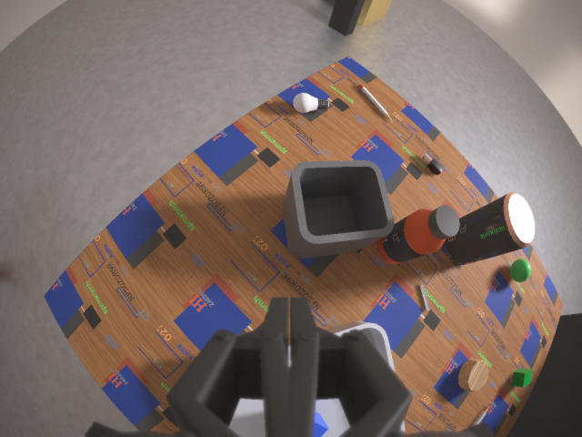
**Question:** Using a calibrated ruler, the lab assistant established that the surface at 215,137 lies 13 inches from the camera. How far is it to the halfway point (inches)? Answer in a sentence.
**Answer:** That would be 6.5 inches.

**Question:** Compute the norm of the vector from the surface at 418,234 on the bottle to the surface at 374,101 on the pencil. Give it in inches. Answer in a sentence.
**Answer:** It comes to 10.2 inches.

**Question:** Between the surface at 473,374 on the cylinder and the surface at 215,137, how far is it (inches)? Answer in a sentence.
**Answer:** It comes to 19.3 inches.

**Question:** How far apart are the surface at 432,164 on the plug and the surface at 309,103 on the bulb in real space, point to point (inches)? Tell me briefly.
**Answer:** 8.2 inches

